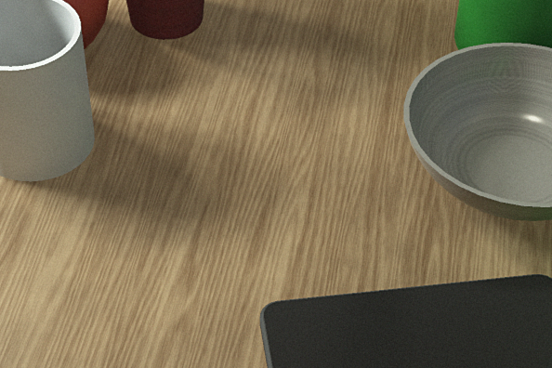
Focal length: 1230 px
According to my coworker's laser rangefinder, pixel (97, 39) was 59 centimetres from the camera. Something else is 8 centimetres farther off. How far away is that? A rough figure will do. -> 67 centimetres
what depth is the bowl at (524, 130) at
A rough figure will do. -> approx. 54 centimetres
